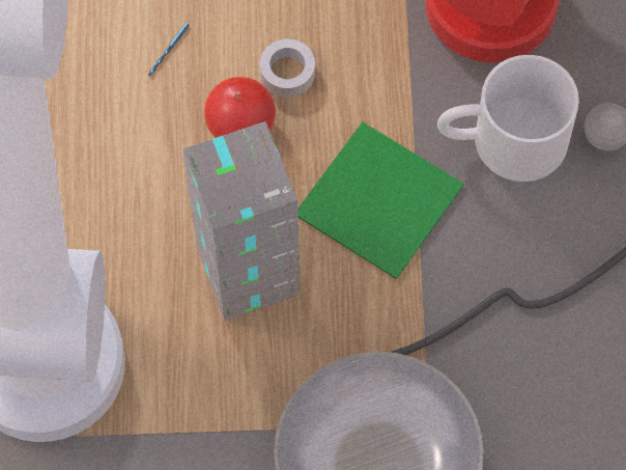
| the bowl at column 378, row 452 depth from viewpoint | 1.75 meters |
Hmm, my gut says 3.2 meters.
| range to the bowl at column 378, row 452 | 1.75 meters |
